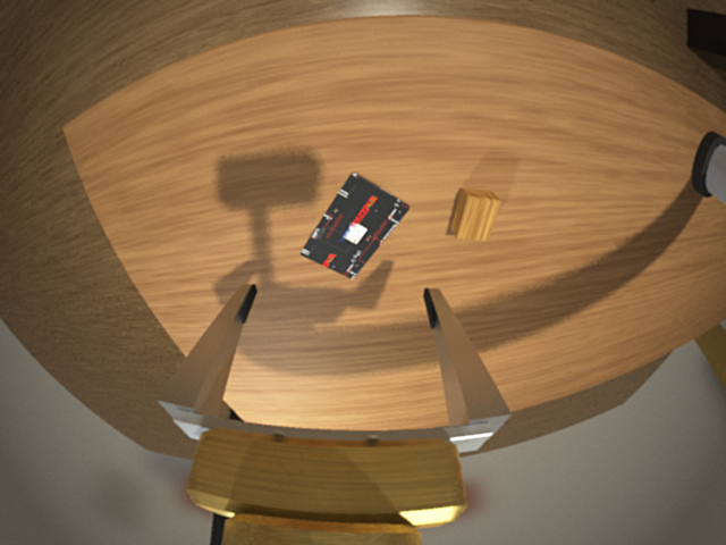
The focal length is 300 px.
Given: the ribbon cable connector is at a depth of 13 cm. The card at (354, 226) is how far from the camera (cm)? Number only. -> 23.4
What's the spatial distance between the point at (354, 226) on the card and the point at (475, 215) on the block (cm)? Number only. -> 9.5
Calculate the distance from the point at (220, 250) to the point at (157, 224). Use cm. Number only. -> 6.7
